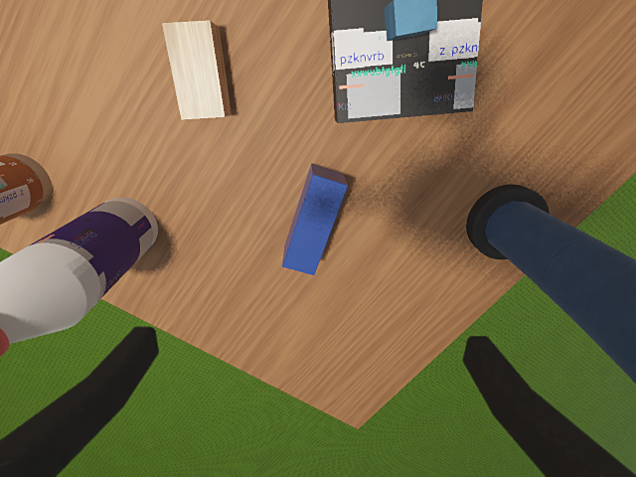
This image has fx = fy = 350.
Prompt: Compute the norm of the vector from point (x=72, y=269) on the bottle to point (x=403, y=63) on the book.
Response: Around 32.9 cm

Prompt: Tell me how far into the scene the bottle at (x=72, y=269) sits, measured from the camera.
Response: Around 26.7 cm

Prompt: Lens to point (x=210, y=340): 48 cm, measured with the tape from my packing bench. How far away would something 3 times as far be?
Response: 144 cm

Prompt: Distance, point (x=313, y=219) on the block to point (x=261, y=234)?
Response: Around 9.1 cm

